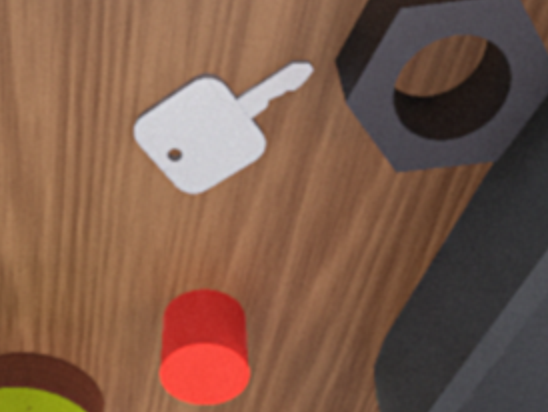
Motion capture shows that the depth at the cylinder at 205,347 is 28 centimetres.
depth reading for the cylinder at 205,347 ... 28 centimetres.
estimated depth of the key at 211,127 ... 25.9 centimetres.
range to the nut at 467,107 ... 25.1 centimetres.
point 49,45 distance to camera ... 24.3 centimetres.
